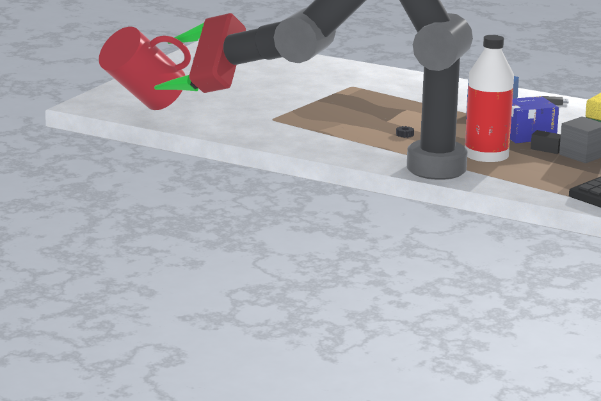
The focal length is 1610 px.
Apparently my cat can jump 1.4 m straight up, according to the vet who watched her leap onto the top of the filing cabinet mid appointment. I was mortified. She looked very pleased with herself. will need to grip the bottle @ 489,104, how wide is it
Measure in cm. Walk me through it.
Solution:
Distance from the camera: about 237.7 cm
Opposite edges: (468, 97), (512, 99)
Span in the image = sqrt((512 - 468)^2 + (99 - 97)^2) = 44 px
Actual span = distance from the camera * span in the image / focal length = 237.7 * 44 / 1610 = 6.5 cm
